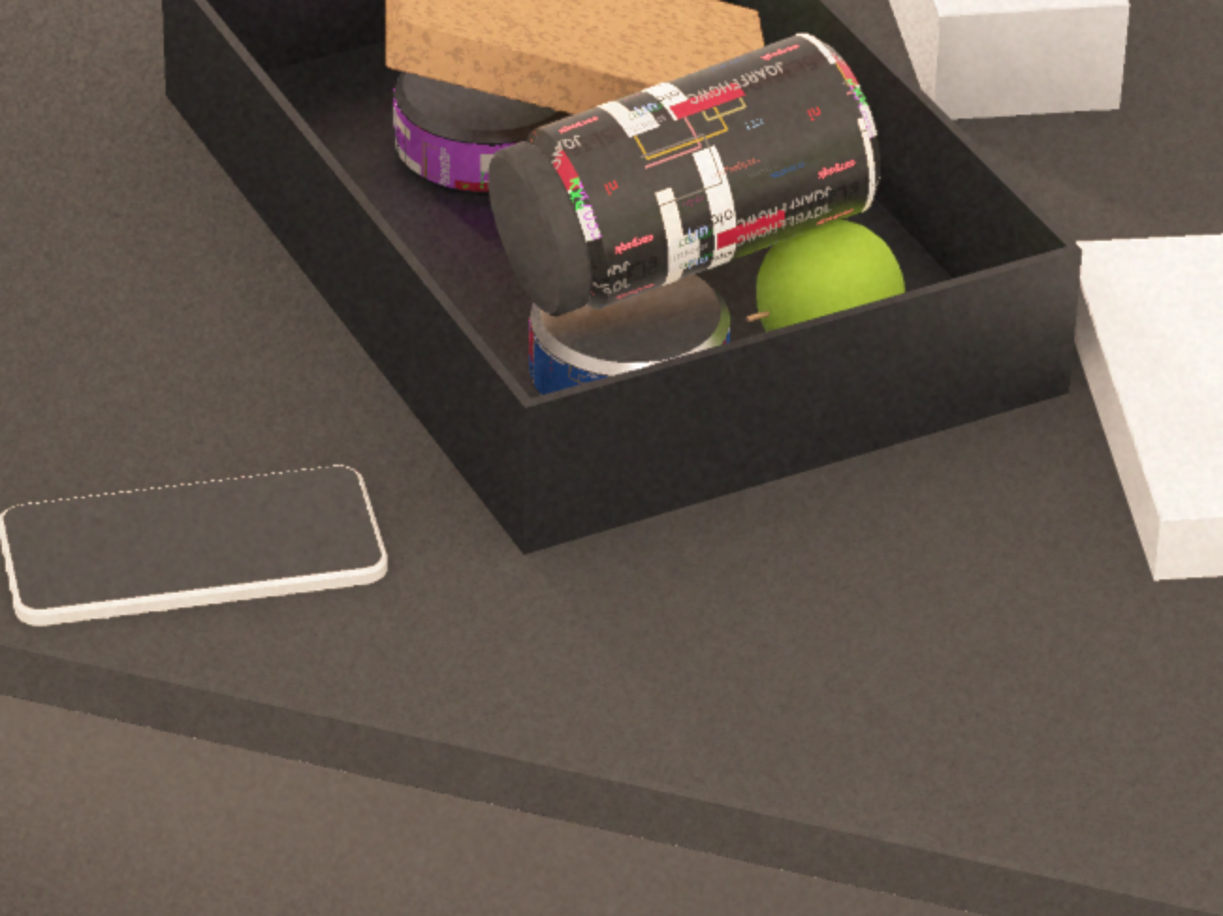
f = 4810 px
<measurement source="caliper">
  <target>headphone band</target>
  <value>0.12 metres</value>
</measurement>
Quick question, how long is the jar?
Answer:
~0.16 metres.
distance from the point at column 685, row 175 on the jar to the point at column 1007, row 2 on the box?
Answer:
~0.29 metres.
